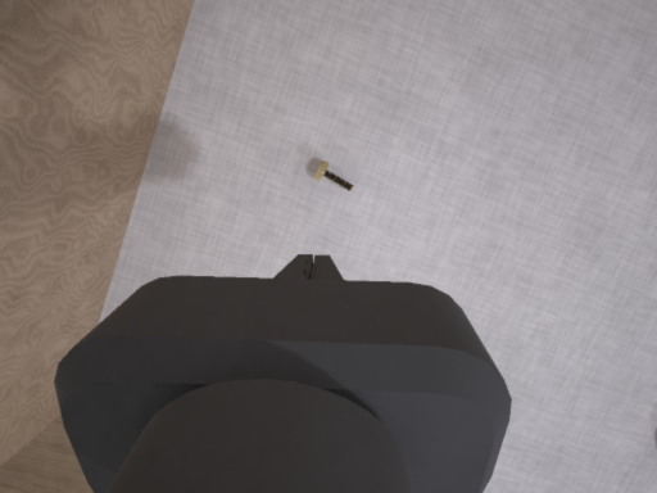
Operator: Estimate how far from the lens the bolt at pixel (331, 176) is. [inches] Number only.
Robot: 12.3
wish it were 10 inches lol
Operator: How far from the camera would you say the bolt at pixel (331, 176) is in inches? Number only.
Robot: 12.3
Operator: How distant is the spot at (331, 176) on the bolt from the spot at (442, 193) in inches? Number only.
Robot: 4.5
